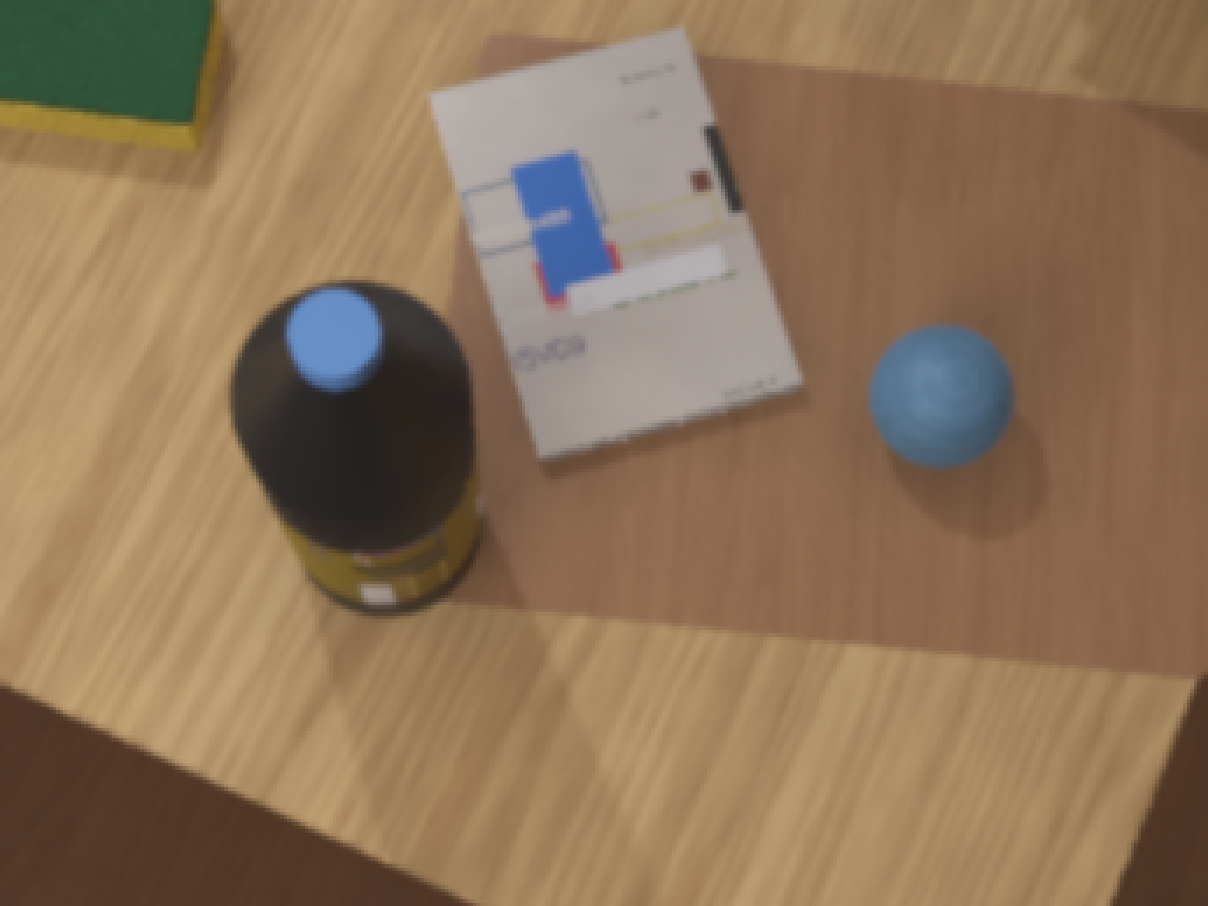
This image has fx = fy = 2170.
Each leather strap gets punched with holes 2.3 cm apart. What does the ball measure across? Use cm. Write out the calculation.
Distance ~ 98.4 cm
Endpoints: (870, 397), (1013, 397)
Apparent size = 1013 - 870 = 143 px
Real size = distance * apparent size / focal length = 98.4 * 143 / 2170 = 6.5 cm
